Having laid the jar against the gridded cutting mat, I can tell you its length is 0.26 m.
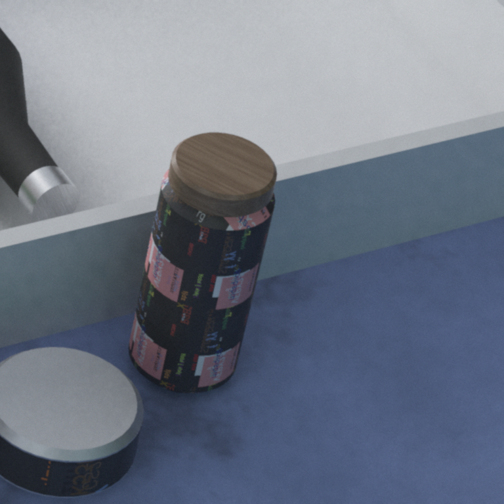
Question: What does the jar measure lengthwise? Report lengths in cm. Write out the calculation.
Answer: Real size = 26.0 cm, as given
There's nothing to calculate: the length is 26.0 cm.
